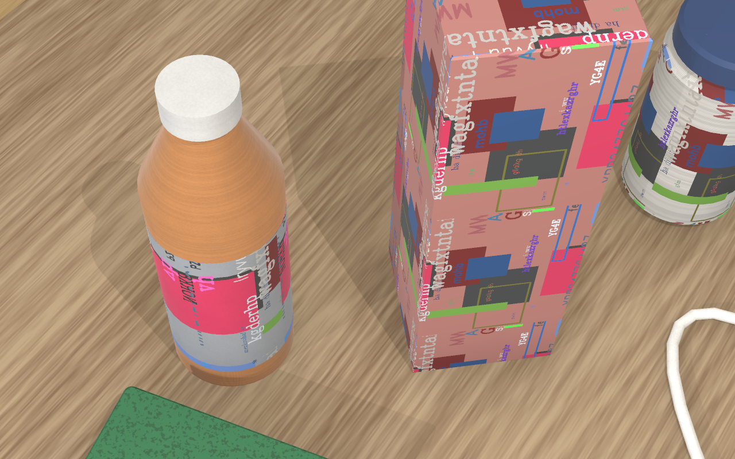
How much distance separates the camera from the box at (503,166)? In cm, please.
The depth is 40.4 cm.
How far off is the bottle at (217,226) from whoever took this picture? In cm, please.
Roughly 41.9 cm from the viewpoint.
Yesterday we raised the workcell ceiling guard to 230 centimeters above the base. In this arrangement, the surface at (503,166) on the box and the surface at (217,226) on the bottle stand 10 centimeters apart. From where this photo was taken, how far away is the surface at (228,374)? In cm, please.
It's 46.9 cm away.
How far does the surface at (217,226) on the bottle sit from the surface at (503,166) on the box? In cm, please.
10 cm
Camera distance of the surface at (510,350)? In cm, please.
48 cm.
